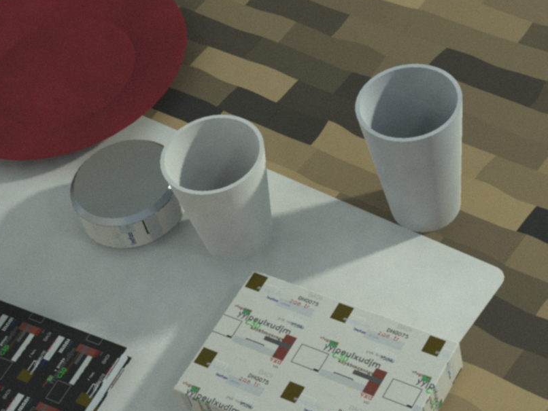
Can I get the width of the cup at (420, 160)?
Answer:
Approximately 6.3 cm
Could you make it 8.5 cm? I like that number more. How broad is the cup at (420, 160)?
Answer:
Approximately 6.3 cm
